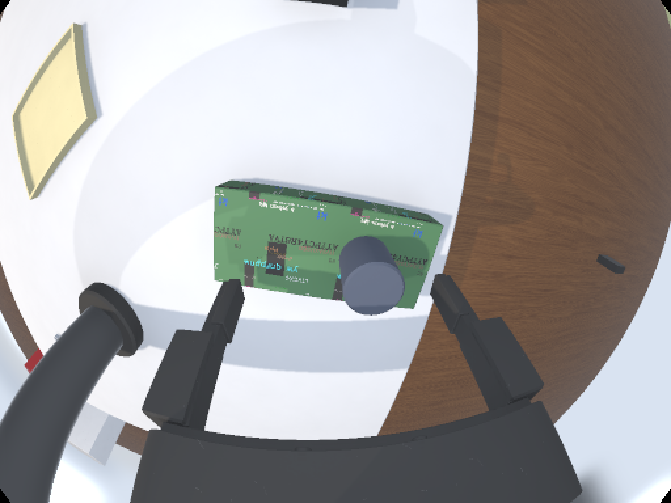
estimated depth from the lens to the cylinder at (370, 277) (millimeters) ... 117
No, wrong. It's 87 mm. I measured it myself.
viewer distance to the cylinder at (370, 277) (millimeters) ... 87
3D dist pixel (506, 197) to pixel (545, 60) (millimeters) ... 589
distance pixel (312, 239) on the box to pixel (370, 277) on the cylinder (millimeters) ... 34
